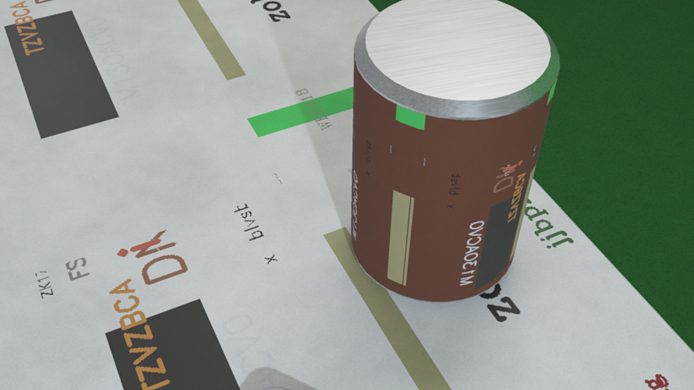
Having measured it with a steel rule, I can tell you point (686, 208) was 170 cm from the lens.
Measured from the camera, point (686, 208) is 170 cm away.
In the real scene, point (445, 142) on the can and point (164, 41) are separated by 27 cm, point to point.
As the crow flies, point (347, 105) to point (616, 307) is 18 cm.
